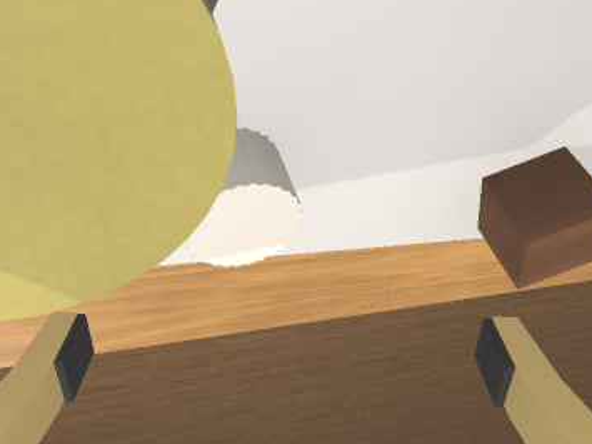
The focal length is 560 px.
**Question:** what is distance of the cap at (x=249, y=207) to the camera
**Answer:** 13.9 centimeters.

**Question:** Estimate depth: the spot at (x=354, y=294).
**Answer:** 23.5 centimeters.

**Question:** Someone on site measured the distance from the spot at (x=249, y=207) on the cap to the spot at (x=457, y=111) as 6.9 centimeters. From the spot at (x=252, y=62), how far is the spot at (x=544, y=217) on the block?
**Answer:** 10.4 centimeters.

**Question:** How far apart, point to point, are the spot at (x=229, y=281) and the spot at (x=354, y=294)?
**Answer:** 5.8 centimeters.

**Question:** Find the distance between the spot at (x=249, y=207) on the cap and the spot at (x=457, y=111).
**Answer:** 6.9 centimeters.

